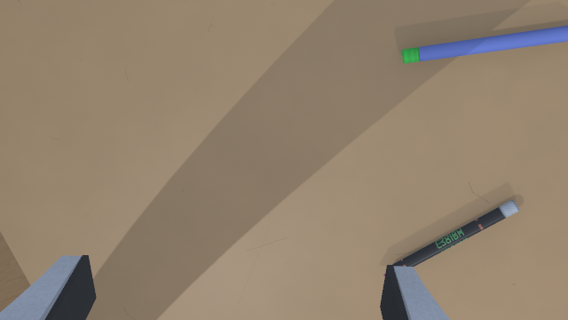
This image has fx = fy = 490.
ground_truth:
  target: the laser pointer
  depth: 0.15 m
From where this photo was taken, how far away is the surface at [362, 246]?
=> The scene depth at the surface at [362, 246] is 0.386 m.
